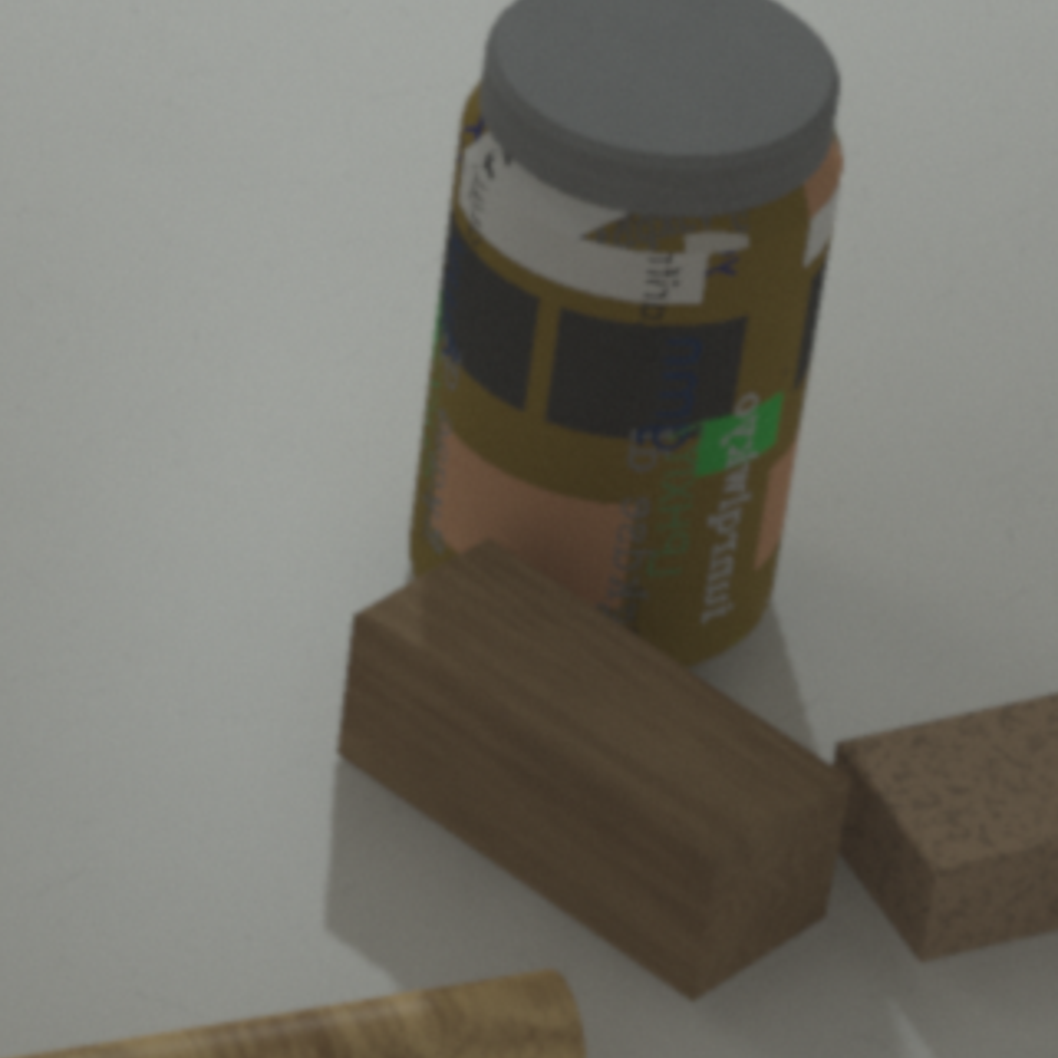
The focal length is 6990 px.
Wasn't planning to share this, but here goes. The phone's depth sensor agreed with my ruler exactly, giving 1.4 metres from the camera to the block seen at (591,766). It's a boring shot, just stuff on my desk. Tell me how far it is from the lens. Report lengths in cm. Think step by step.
Distance from the camera: about 140.0 cm, as given
There's nothing to calculate: the depth is 140.0 cm.
